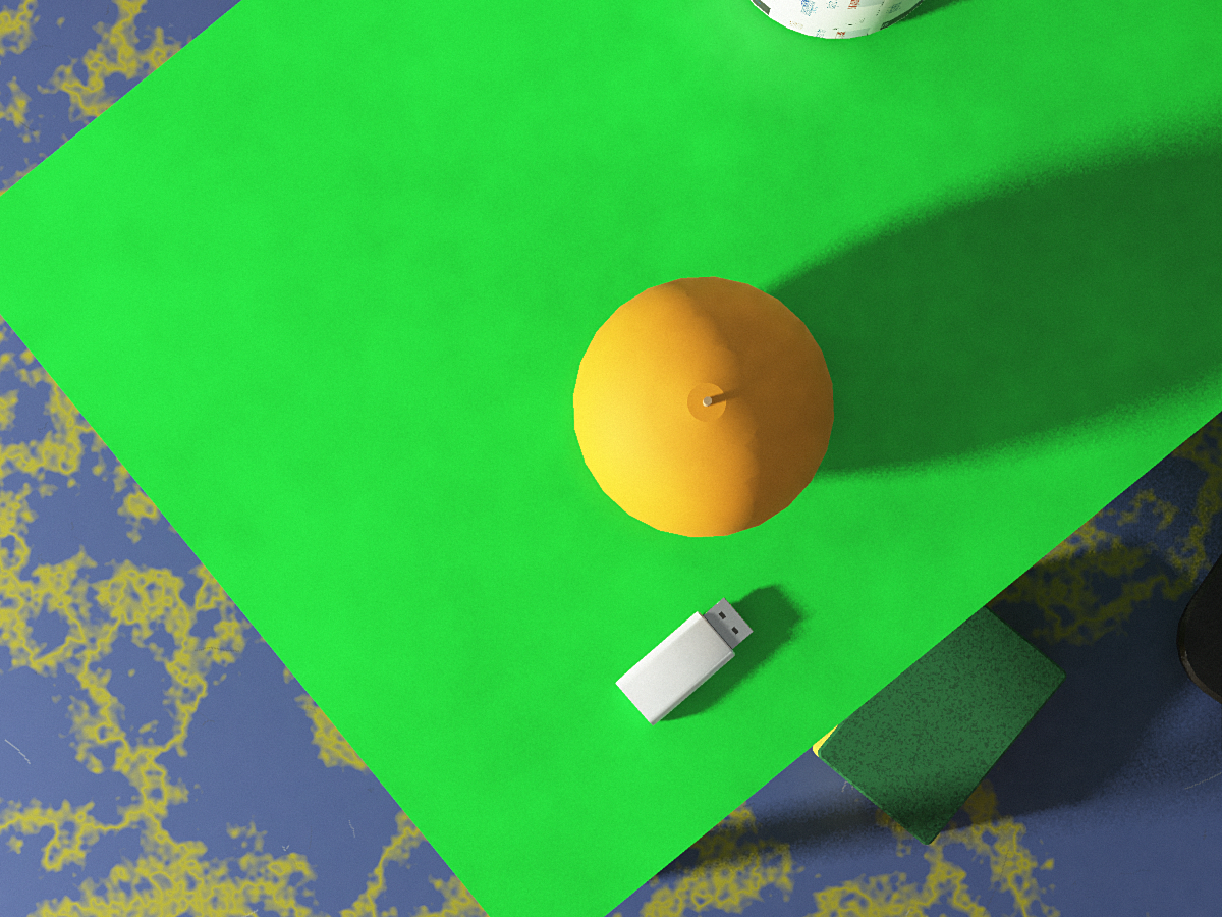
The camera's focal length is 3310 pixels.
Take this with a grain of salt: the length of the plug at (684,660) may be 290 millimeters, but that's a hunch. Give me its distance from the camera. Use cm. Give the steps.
Actual size ≈ 4.3 cm
Edge pixels: (634, 703), (738, 613)
Size in pixels = √((738 - 634)² + (703 - 613)²) = 138 px
Distance = focal length · actual size / size in pixels = 3310 · 4.3 / 138 = 103.1 cm
